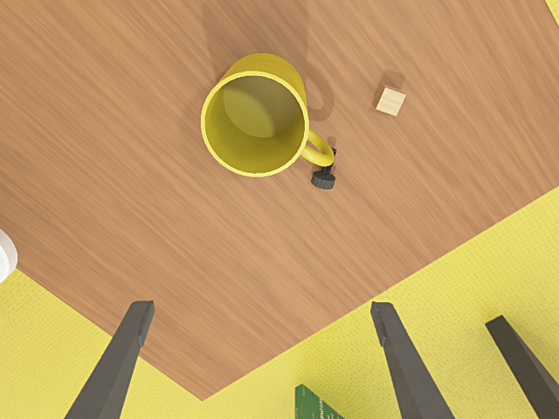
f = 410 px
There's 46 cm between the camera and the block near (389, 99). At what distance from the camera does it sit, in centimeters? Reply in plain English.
46 centimeters.

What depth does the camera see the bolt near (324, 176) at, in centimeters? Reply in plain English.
It's 51.1 centimeters away.

